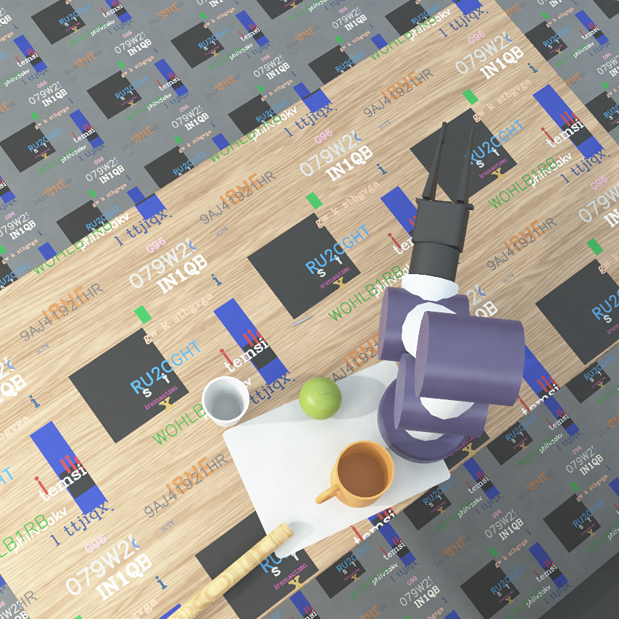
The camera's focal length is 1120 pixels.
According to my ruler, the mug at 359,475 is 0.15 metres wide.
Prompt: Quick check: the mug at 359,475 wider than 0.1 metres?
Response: Yes

